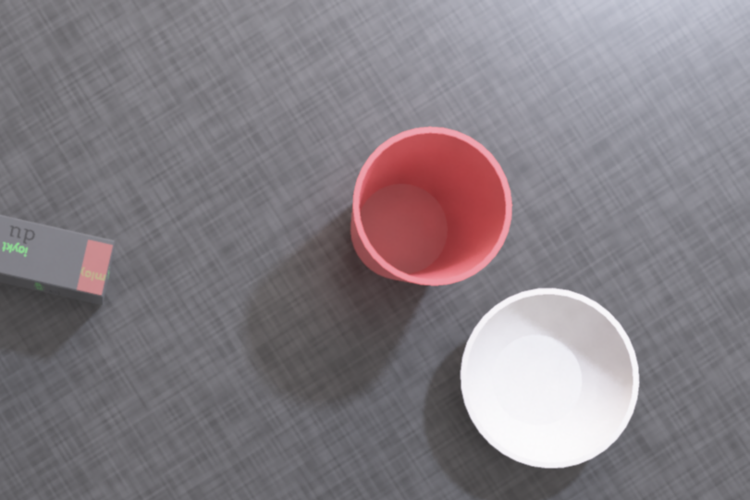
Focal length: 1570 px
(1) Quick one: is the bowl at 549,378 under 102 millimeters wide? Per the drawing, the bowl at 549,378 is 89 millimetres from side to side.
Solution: Yes.
